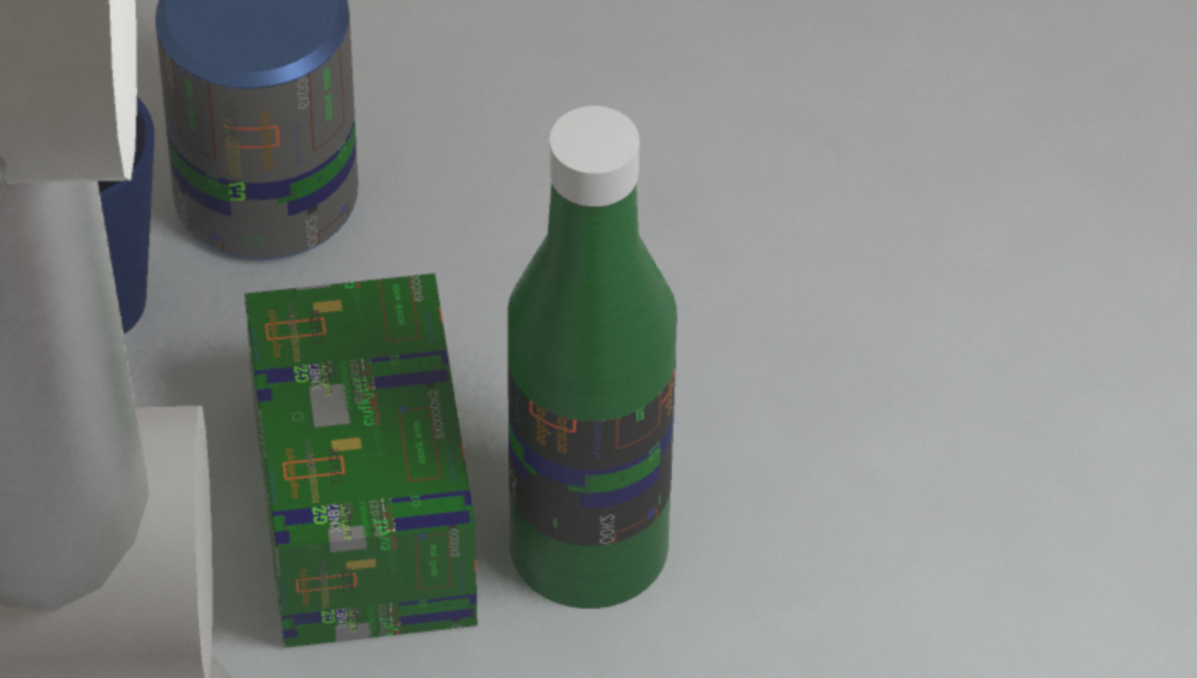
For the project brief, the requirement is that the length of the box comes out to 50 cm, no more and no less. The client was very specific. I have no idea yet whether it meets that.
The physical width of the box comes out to 7 cm.
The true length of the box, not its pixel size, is 13 cm.
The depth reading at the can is 167 cm.
